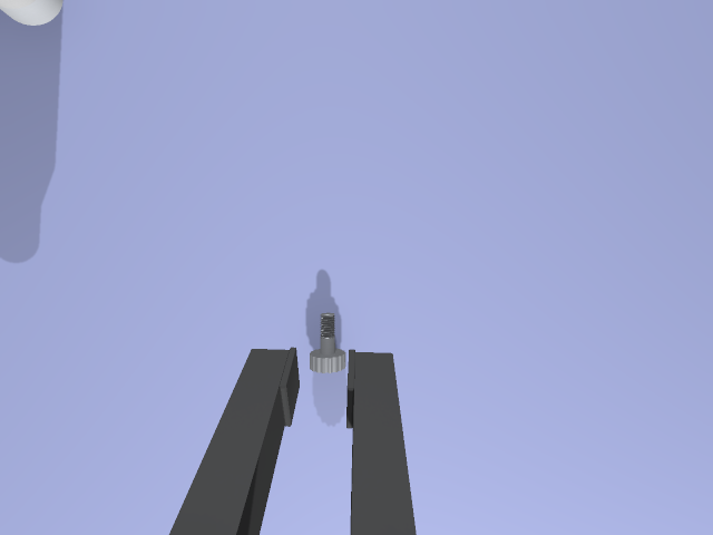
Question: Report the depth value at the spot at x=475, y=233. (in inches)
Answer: 10.2

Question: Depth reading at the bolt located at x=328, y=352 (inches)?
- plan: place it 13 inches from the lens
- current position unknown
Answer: 9

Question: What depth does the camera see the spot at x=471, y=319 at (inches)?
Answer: 10.2

